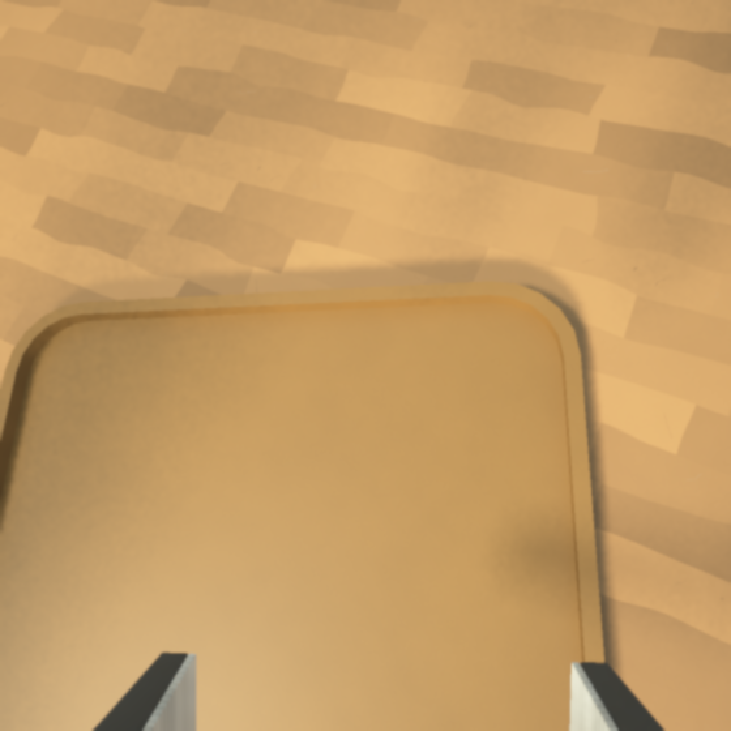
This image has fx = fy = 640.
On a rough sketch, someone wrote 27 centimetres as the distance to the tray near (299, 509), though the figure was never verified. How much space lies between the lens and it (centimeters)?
Approximately 22.7 centimetres

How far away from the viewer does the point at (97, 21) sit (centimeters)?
Approximately 33.7 centimetres

